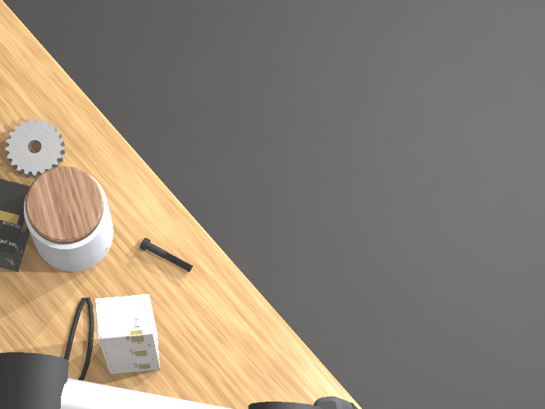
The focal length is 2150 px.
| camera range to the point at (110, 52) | 10 ft |
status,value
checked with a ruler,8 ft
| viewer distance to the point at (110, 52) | 8 ft |
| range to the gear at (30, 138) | 6 ft |
